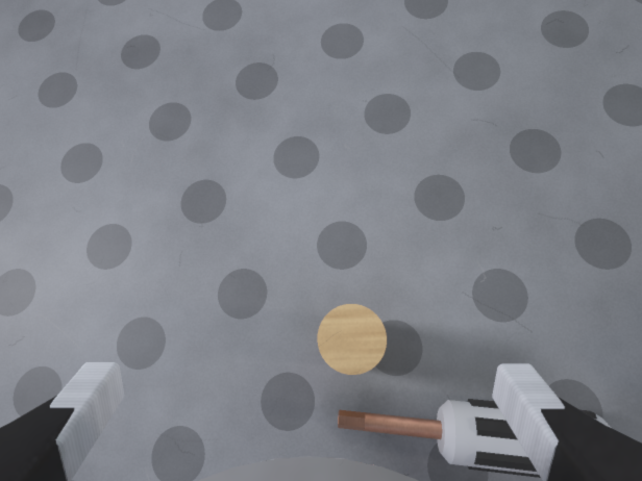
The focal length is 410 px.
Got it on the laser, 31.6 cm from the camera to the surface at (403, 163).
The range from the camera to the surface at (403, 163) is 31.6 cm.
